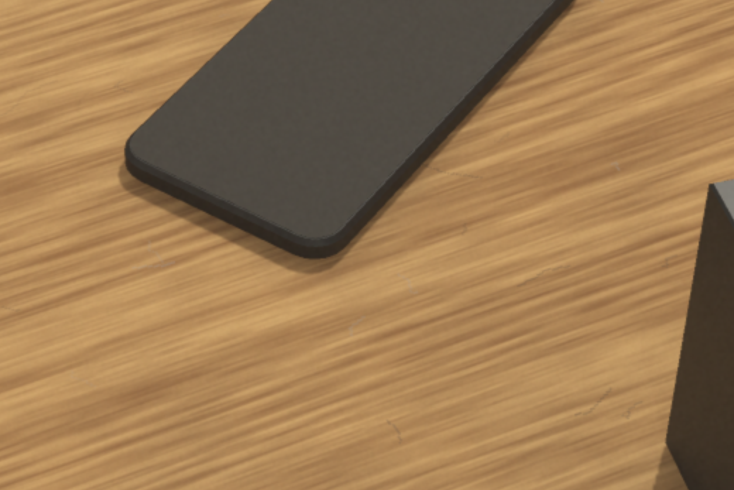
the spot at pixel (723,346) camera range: 71.7 cm.
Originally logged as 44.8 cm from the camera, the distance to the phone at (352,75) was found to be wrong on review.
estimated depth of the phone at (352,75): 86.4 cm.
